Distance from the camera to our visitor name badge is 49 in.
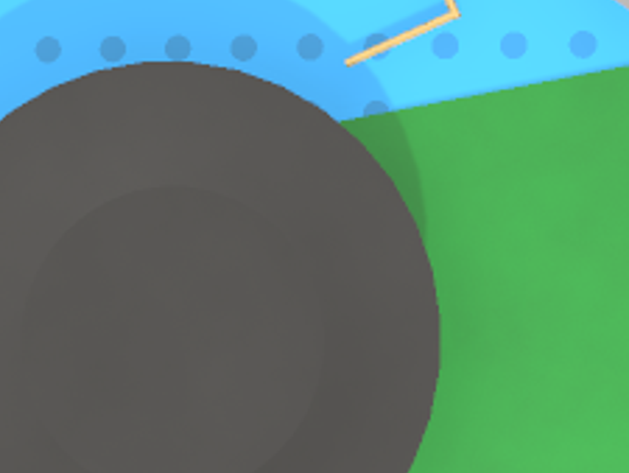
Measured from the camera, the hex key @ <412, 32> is 19 in away.
